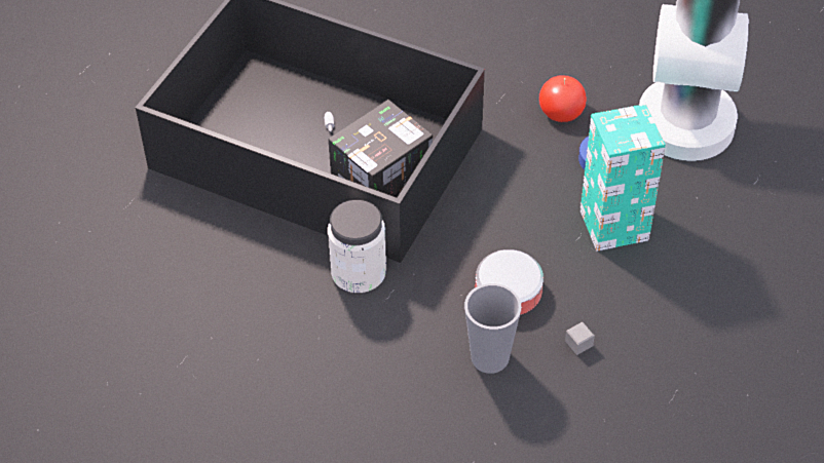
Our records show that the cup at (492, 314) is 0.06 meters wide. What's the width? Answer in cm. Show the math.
Real size ≈ 6.0 cm (your figure)
There's nothing to calculate: the width is 6.0 cm.
